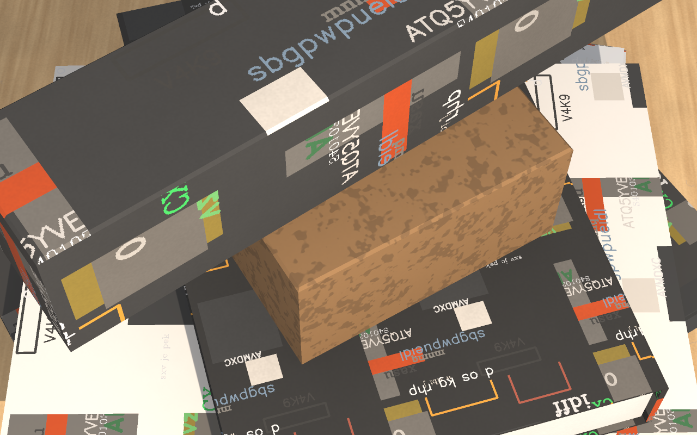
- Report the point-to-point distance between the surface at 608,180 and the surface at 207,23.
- 16 centimeters
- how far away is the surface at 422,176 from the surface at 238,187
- 5.7 centimeters
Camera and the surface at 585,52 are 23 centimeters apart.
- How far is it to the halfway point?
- 11.5 centimeters
